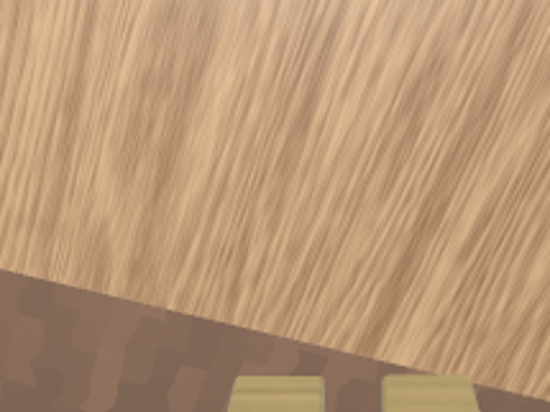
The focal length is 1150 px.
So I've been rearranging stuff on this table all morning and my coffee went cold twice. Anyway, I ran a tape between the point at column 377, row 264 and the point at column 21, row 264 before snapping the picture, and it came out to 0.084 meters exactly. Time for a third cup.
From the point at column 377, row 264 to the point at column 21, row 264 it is 0.084 meters.
